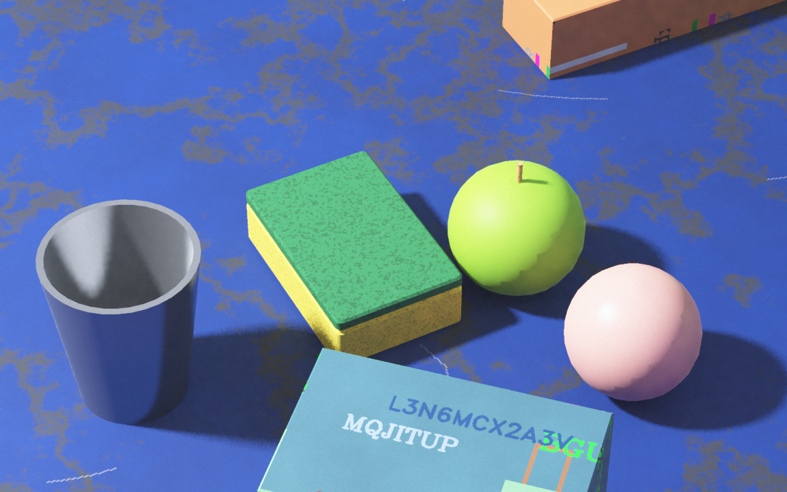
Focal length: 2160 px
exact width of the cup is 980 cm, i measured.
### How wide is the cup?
That 980 cm doesn't fit this picture. I'd estimate 5.9 cm.

